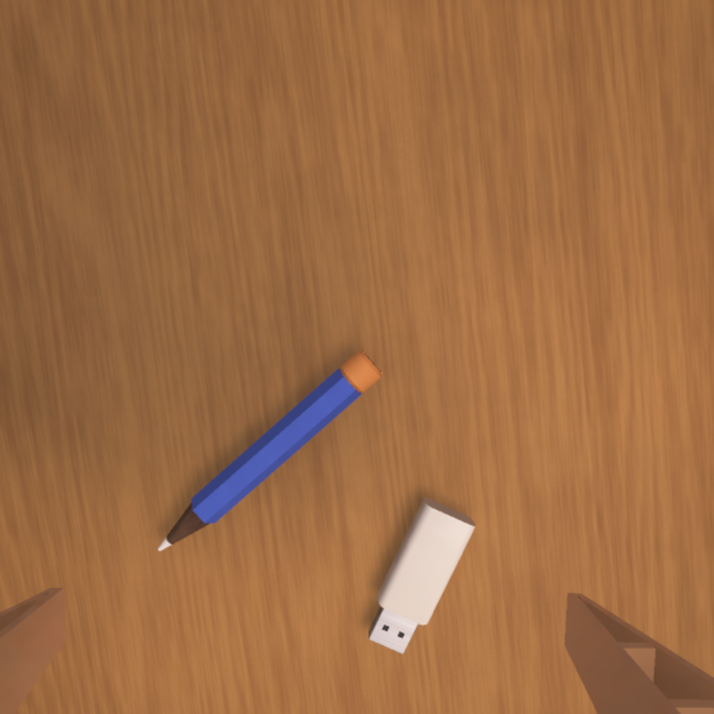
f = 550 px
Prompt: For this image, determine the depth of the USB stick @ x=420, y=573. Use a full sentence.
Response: The scene depth at the USB stick @ x=420, y=573 is 17 centimetres.

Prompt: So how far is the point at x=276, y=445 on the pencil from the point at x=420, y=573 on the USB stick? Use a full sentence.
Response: As the crow flies, the point at x=276, y=445 on the pencil to the point at x=420, y=573 on the USB stick is 6 centimetres.

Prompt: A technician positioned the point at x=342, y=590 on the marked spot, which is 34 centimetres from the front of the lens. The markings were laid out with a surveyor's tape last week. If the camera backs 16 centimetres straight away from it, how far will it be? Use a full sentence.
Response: It works out to 50 centimetres.

